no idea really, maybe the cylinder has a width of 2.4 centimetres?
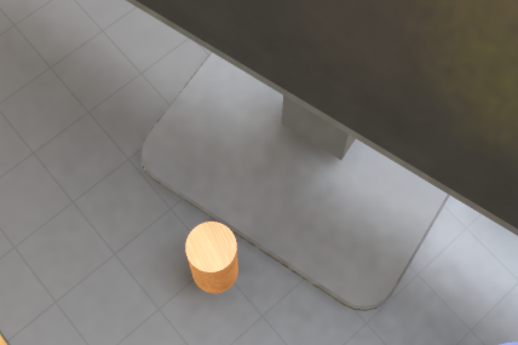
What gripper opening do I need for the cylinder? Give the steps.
Distance ≈ 53.3 cm
Opposite edges: (188, 258), (237, 255)
Apparent size = √((237 - 188)² + (258 - 255)²) = 49 px
Focal length ≈ 820 px
Real size = distance × apparent size / focal length = 53.3 × 49 / 820 = 3.2 cm
